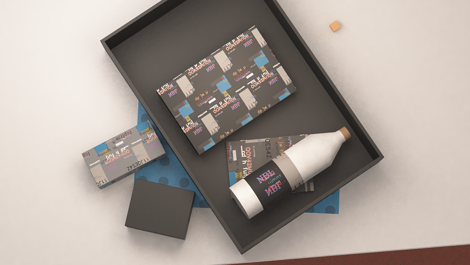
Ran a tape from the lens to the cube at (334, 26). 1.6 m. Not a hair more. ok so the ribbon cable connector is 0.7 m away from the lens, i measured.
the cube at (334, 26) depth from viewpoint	1.6 m
